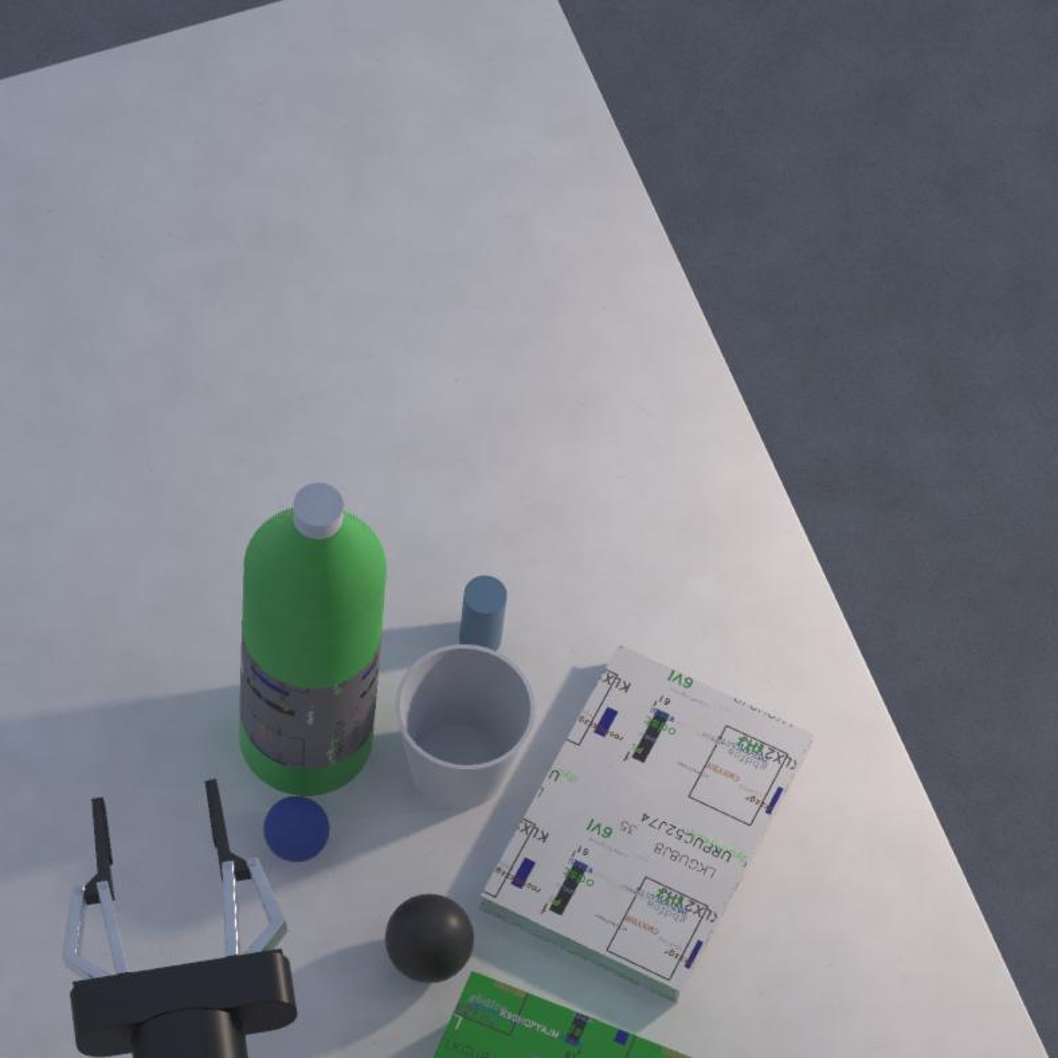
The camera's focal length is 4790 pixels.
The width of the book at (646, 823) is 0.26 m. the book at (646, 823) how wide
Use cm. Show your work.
Real span = 26.0 cm (as stated)
There's nothing to calculate: the width is 26.0 cm.
